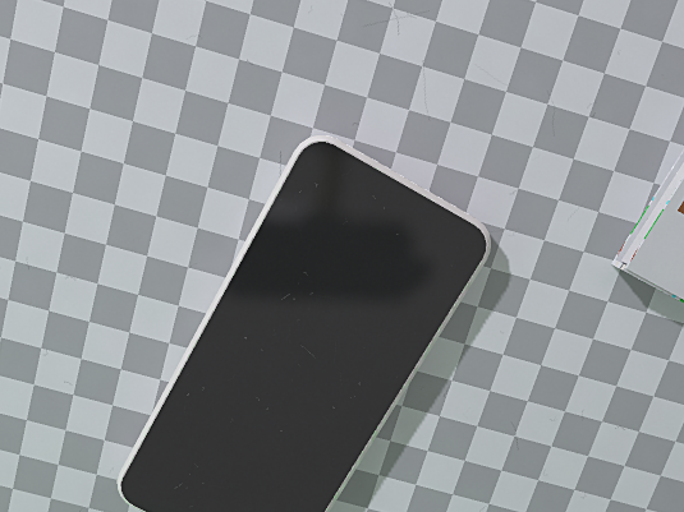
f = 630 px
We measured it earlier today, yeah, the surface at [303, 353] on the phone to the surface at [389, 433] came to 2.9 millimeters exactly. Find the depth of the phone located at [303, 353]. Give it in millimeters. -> 218 millimeters
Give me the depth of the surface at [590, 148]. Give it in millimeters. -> 212 millimeters
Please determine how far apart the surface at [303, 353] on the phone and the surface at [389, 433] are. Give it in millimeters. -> It looks closer to 47 millimeters, so I'd double-check that 2.9 millimeters.
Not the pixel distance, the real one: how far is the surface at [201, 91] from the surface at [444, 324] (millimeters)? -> 114 millimeters
